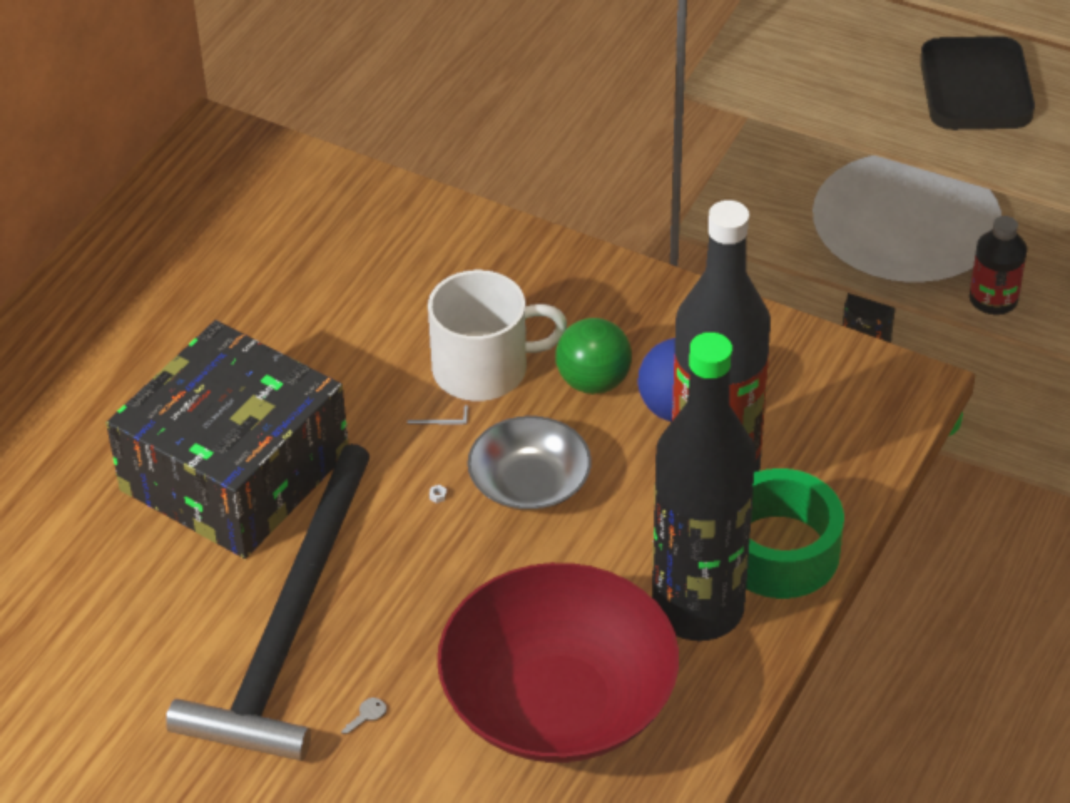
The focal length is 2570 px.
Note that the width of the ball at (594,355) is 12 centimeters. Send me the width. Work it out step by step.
Real span ≈ 12.0 cm (your figure)
Answer: 12.0 cm
